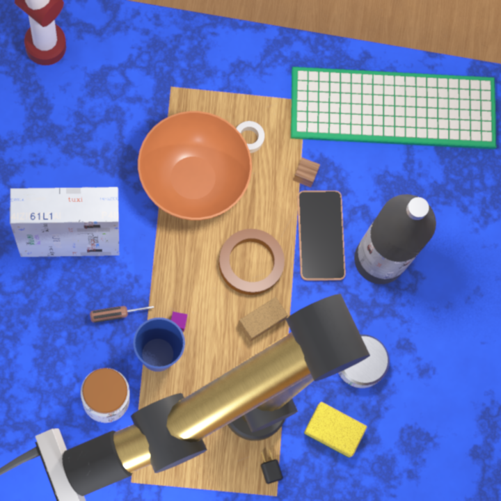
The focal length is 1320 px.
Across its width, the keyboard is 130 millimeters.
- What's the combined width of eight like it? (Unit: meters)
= 1.04
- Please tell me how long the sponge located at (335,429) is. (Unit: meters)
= 0.08
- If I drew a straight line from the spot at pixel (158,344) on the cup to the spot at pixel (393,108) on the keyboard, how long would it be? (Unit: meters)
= 0.58
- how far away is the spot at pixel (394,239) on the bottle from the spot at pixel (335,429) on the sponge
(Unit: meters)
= 0.34
